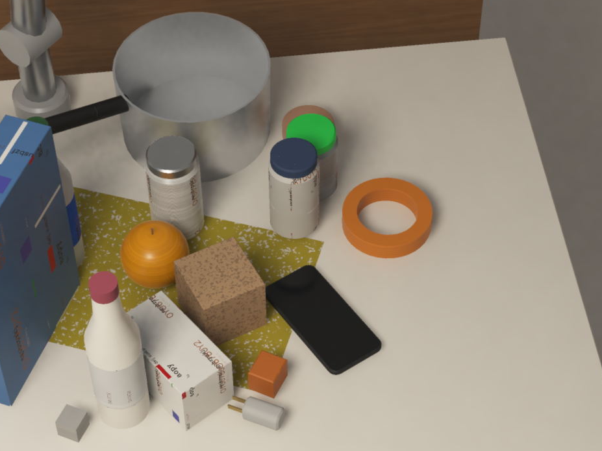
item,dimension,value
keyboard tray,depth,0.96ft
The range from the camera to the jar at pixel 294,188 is 6.1ft.
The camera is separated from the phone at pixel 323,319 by 6.1ft.
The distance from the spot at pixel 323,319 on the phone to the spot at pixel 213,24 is 1.5ft.
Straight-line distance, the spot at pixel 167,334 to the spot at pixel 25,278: 0.6ft.
